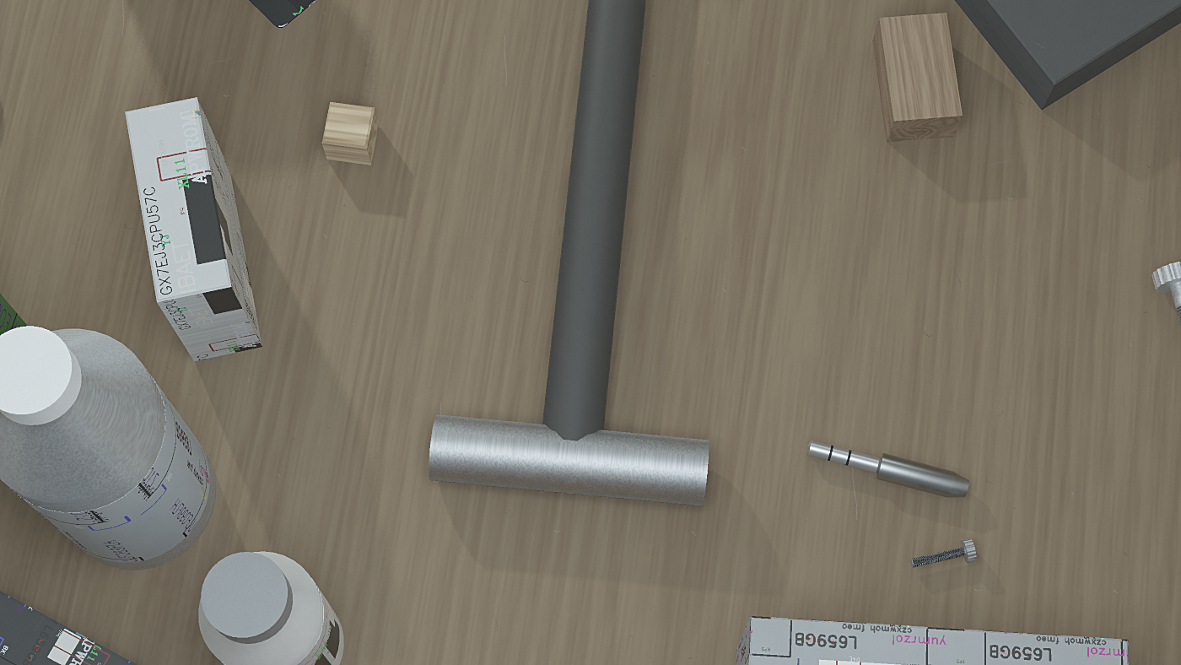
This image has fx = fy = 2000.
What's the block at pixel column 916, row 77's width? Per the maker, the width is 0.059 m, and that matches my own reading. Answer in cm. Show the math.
True size ≈ 5.9 cm, as given
Answer: 5.9 cm
